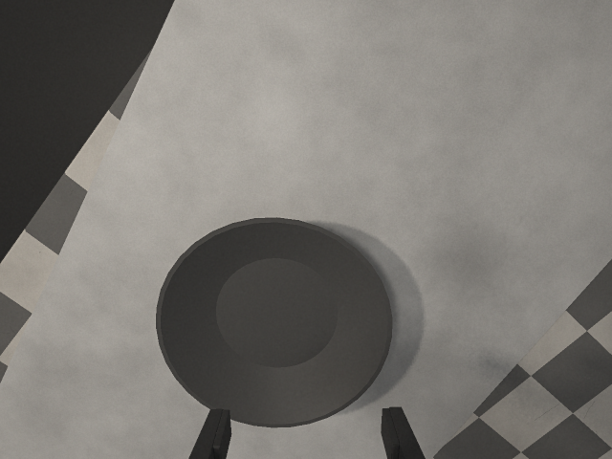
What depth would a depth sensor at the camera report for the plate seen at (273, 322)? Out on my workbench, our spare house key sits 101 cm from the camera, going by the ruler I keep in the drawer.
around 26 cm
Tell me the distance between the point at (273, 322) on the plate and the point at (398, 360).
around 10 cm
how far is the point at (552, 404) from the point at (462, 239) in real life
around 16 cm
